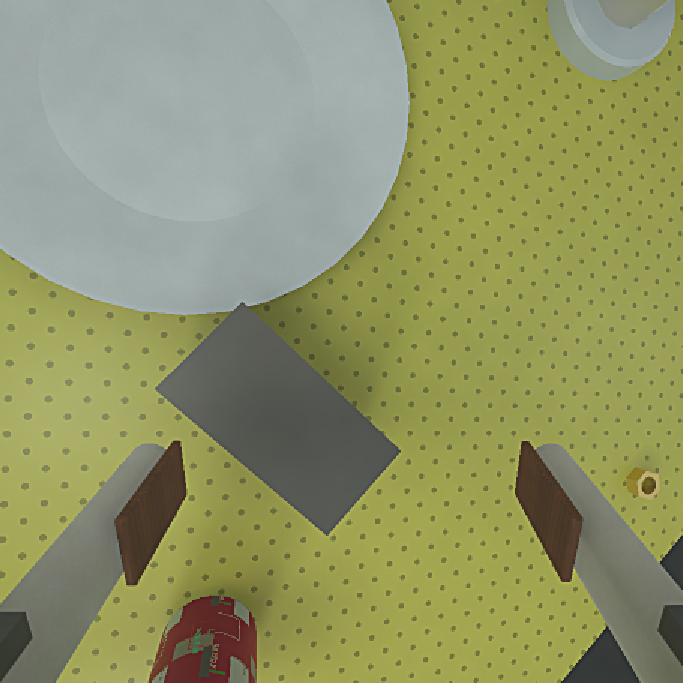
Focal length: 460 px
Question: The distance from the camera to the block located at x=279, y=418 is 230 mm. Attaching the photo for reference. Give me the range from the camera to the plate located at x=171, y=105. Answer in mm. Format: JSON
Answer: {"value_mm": 296}

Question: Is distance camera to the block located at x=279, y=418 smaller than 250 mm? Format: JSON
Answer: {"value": true}

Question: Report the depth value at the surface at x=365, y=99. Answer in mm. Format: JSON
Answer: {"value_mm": 307}

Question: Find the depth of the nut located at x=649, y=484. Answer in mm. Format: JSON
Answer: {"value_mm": 366}

